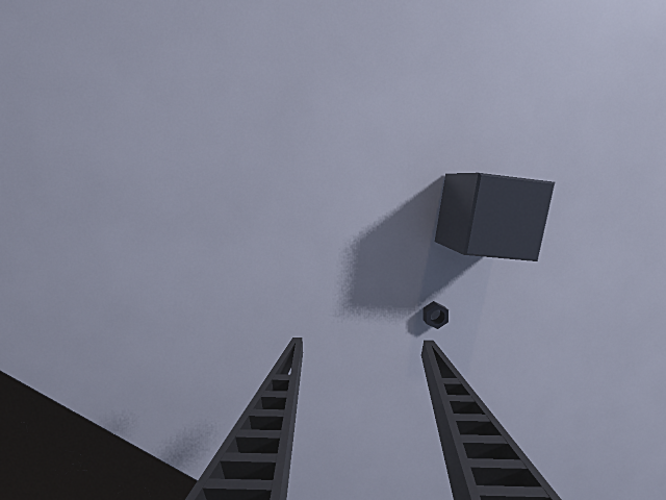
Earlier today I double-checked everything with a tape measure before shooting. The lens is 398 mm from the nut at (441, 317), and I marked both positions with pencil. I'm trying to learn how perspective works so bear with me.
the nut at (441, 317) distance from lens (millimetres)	398
